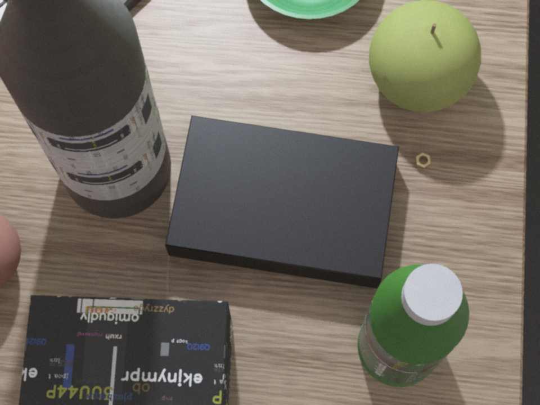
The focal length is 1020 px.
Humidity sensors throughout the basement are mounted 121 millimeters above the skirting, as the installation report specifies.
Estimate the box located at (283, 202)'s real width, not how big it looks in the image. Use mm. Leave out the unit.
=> 97
